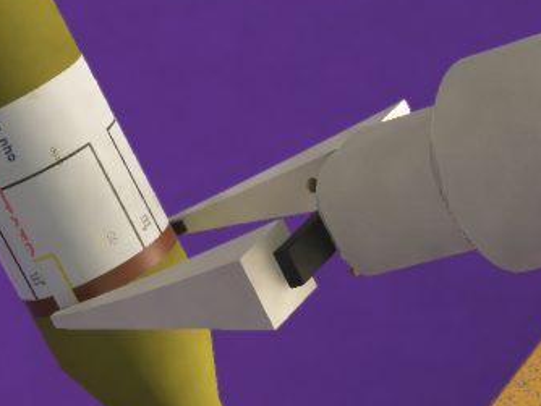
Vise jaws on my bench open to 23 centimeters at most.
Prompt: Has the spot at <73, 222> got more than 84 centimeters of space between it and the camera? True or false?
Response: False

